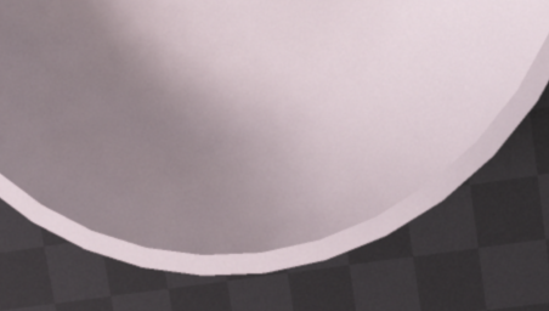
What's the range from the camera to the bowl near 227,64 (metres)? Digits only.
0.141

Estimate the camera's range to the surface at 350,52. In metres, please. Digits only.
0.14

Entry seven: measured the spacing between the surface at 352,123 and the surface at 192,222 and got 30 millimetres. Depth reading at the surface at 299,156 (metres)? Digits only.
0.136

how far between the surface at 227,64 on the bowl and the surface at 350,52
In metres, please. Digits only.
0.02

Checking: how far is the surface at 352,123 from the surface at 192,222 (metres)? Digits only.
0.03

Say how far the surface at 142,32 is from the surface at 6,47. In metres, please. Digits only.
0.023

